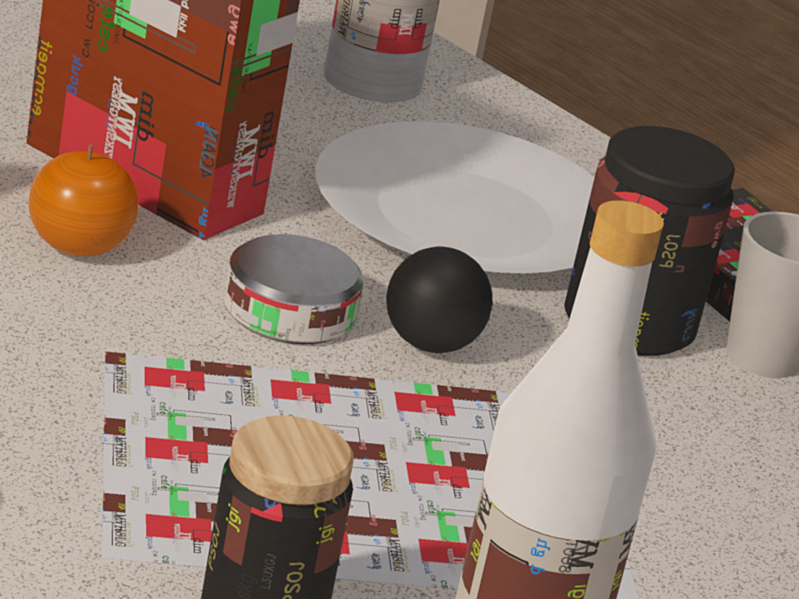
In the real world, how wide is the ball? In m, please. About 0.07m.
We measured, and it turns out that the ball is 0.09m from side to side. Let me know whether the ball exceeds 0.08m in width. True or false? true
